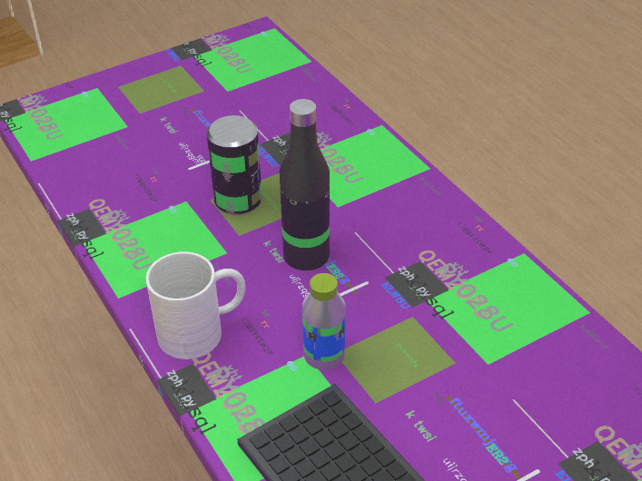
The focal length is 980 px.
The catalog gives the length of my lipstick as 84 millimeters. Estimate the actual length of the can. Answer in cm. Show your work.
Distance ≈ 129.3 cm
Endpoints: (230, 115), (240, 214)
Span in the image = √((240 - 230)² + (214 - 115)²) = 100 px
True span = distance · span in the image / focal length = 129.3 · 100 / 980 = 13.2 cm
